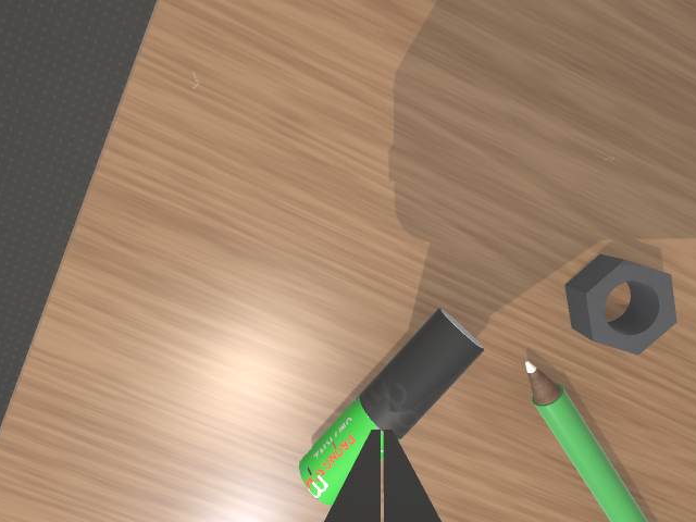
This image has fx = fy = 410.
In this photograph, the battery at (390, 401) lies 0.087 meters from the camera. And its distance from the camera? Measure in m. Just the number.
0.087

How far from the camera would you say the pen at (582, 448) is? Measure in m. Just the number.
0.091

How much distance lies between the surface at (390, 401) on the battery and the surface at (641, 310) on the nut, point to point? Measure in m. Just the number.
0.061

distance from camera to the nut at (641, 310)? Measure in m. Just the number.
0.089

